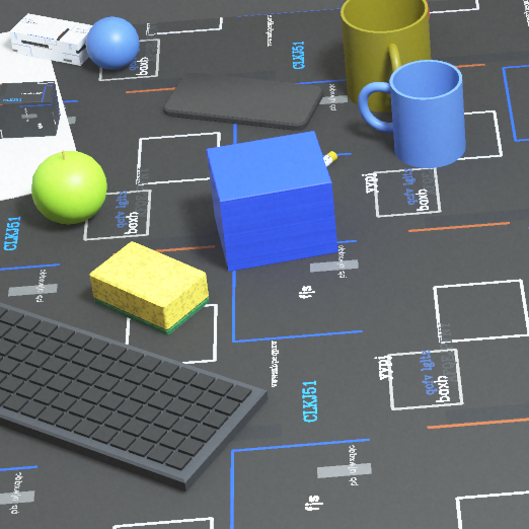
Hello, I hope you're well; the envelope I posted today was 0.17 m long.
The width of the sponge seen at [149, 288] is 0.07 m.
